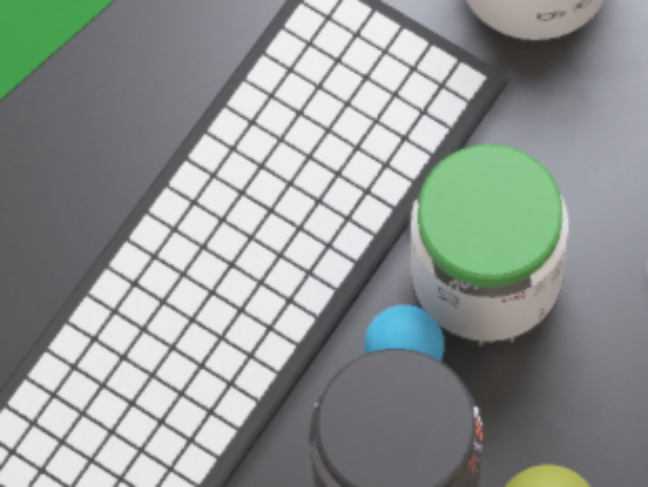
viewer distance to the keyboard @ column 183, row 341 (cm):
194
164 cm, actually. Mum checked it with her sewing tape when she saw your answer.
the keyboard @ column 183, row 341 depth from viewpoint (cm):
164
